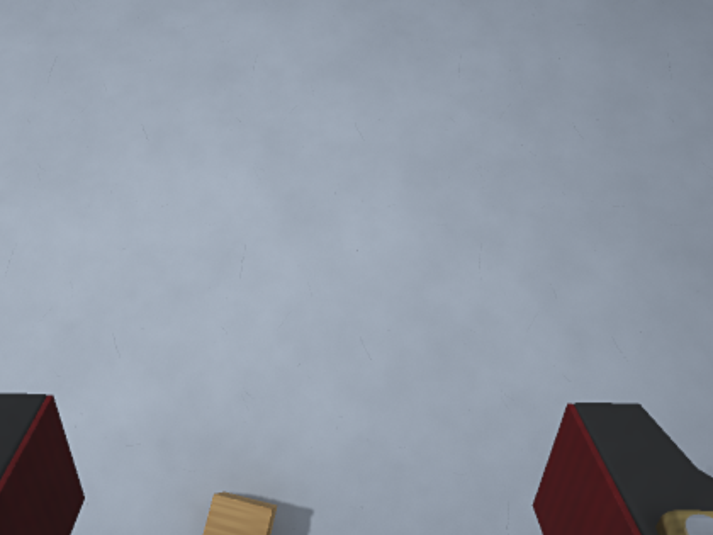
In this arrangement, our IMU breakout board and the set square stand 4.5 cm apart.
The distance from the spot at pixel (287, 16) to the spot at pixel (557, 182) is 26.8 cm.
